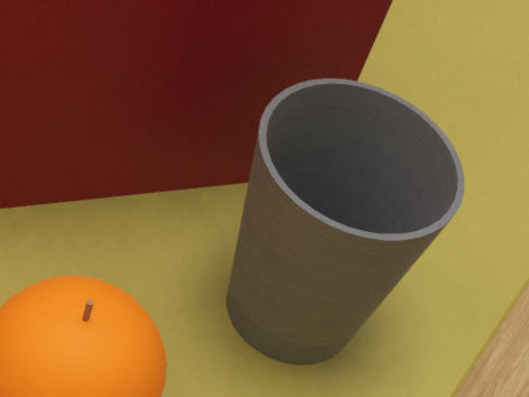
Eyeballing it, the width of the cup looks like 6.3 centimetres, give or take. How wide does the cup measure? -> 7.6 centimetres.
